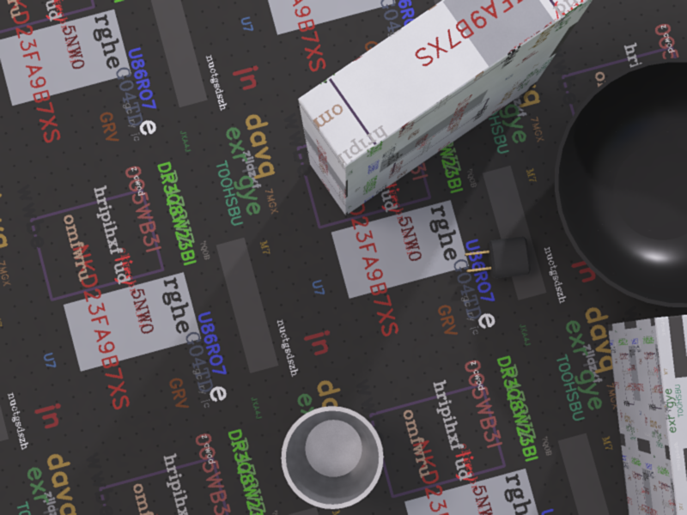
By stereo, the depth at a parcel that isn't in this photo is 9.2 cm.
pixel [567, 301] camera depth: 109.2 cm
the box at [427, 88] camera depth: 82.6 cm
